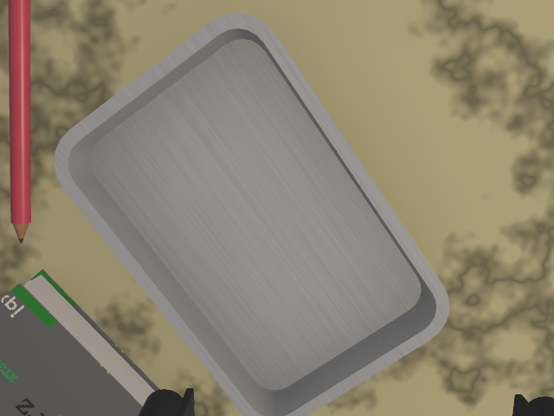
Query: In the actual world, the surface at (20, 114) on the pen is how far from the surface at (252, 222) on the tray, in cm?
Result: 11.3 cm
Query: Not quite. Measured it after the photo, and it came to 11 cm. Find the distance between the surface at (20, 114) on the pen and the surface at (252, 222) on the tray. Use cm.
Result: 11 cm
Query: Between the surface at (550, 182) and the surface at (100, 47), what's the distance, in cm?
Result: 20.9 cm
